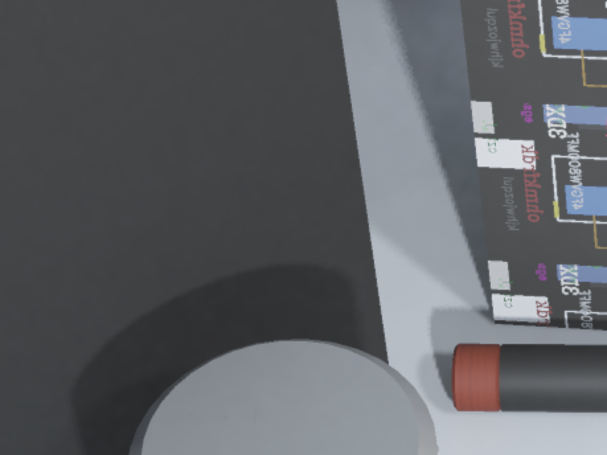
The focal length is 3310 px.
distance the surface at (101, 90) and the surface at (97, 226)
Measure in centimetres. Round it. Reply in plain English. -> I'd say 4 centimeters.
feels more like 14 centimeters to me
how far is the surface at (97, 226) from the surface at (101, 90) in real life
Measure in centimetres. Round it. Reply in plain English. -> It comes to 4 centimeters.
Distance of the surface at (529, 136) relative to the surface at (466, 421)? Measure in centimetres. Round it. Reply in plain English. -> Close to 9 centimeters.
